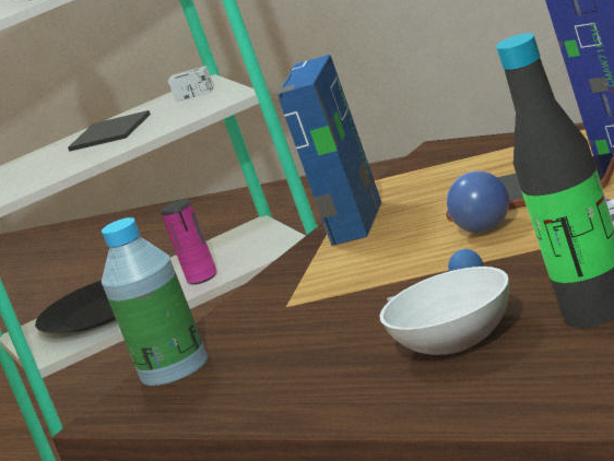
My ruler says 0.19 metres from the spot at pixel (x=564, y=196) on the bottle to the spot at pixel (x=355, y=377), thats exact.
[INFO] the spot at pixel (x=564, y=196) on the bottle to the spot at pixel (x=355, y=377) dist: 0.19 metres.
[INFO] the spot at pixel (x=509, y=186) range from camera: 1.63 metres.
